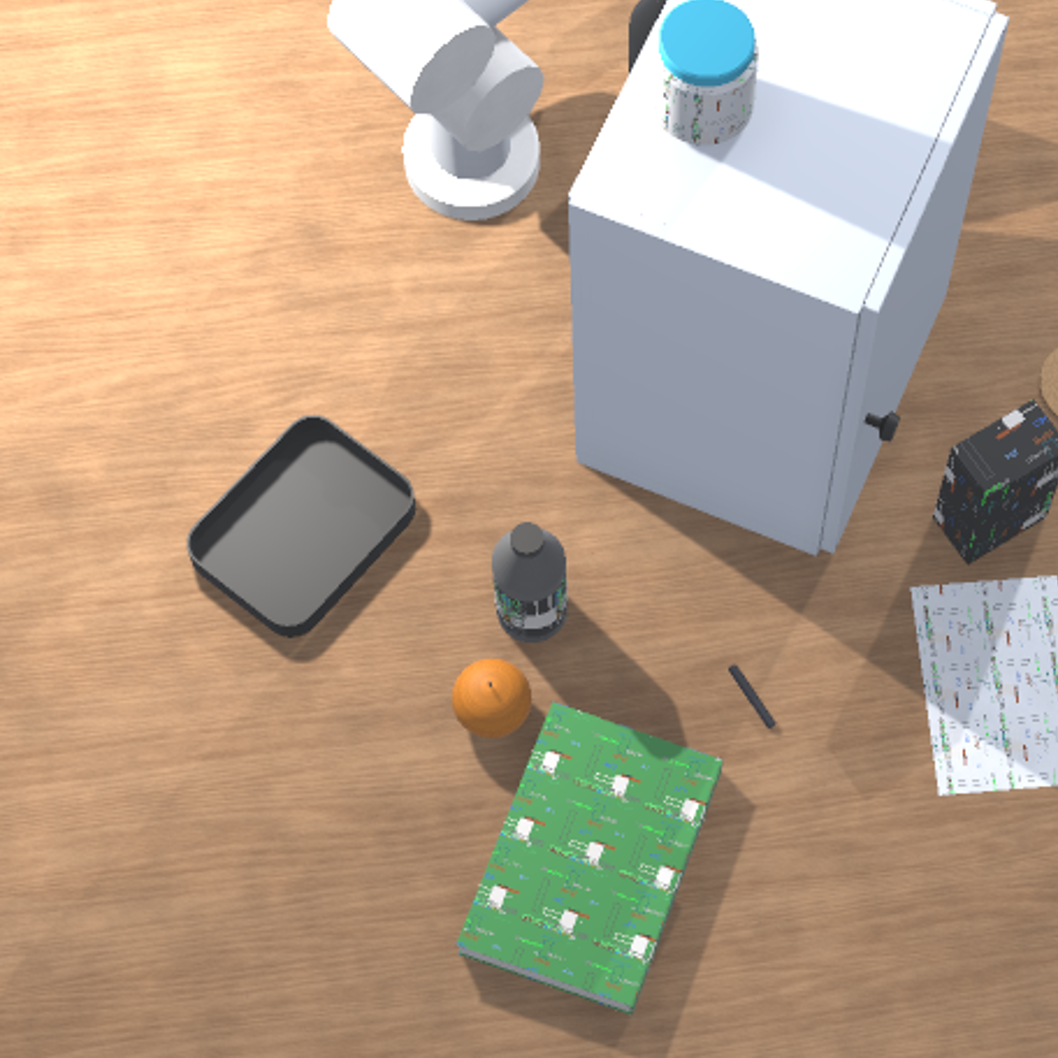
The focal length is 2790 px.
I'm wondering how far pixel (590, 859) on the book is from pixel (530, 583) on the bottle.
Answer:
~0.26 m.
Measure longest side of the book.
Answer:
~0.25 m.
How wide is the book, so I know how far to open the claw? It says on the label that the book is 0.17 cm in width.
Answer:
It looks closer to 0.17 m, so I'd double-check that 0.17 cm.
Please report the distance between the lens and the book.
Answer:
~2.52 m.
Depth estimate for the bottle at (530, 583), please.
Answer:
~2.52 m.
